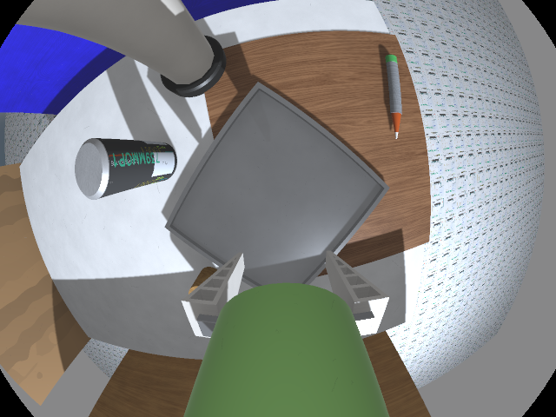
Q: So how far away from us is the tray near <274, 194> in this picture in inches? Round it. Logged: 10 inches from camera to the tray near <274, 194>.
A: 10 inches
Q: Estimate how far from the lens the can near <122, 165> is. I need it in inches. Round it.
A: 5 inches
